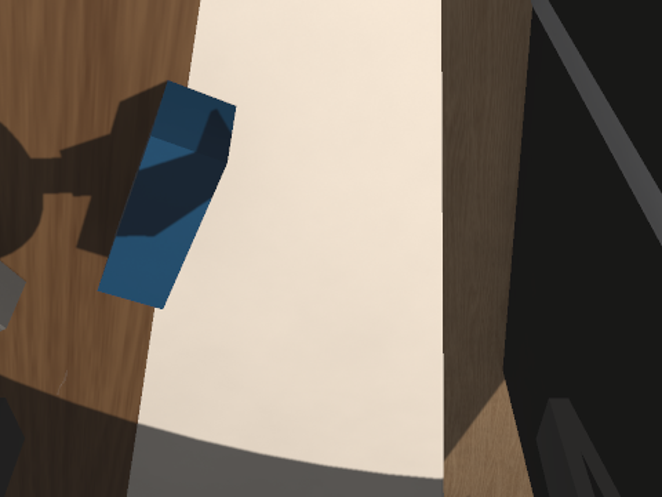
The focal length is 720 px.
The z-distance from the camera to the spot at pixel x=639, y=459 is 28.2 in.
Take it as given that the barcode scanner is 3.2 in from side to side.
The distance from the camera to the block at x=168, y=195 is 10.2 in.
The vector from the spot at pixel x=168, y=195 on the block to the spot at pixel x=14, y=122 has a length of 3 in.
